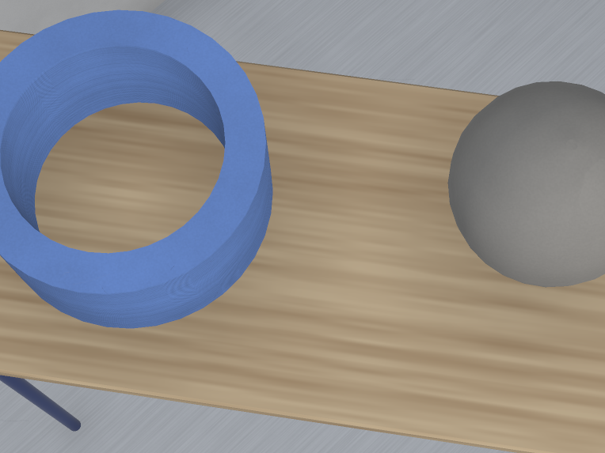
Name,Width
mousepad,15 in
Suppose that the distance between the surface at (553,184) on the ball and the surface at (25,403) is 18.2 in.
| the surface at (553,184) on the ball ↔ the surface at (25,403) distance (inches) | 18.2 |
